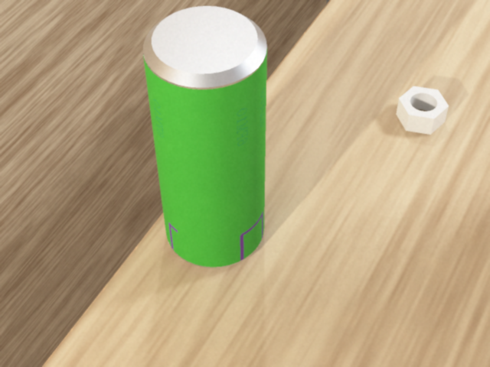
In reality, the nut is 29 mm wide.
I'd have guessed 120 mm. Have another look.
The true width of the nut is 29 mm.
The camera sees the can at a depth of 362 mm.
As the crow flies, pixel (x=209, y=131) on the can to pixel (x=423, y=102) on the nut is 200 mm.
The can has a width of 51 mm.
